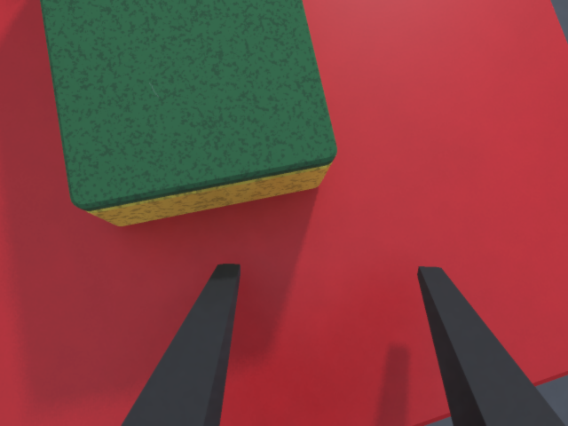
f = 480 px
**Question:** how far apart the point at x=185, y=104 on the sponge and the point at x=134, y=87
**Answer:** About 0.6 inches apart.

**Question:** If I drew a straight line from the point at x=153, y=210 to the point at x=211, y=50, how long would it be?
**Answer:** It comes to 2 inches.

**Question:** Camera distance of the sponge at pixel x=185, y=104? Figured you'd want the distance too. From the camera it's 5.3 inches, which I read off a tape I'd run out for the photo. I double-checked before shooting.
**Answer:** According to the information above, 5.3 inches.

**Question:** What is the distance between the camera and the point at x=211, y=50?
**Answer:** That's 5.4 inches.

